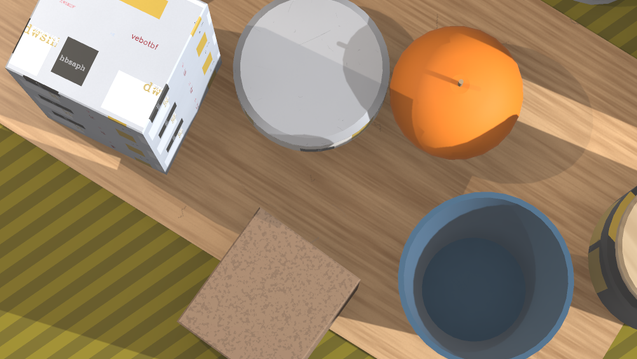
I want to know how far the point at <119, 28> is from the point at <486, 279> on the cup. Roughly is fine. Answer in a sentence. The 3D distance between the point at <486, 279> on the cup and the point at <119, 28> comes to 29 cm.
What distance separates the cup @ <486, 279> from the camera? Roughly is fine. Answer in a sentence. Along the camera's viewing axis, the cup @ <486, 279> is 132 cm out.
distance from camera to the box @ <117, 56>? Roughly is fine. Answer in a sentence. The depth of the box @ <117, 56> is 114 cm.
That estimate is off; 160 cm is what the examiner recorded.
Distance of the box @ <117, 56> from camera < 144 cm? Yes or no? no
